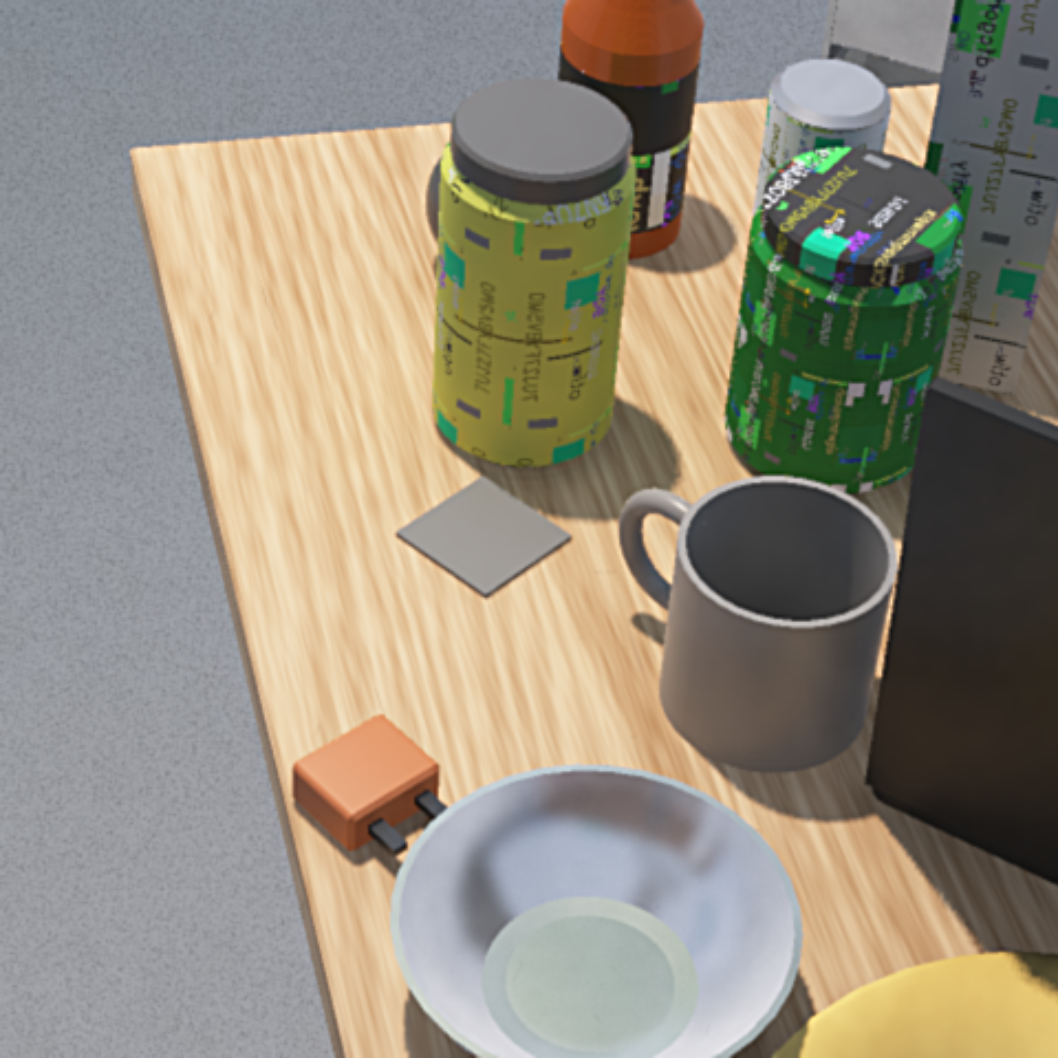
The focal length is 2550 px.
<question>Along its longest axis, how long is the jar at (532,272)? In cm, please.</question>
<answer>16.4 centimeters</answer>
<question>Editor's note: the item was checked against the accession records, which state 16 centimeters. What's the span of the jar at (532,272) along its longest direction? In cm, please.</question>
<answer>16 centimeters</answer>
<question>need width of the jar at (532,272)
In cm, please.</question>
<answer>7.5 centimeters</answer>
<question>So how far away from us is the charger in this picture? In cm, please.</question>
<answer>90.5 centimeters</answer>
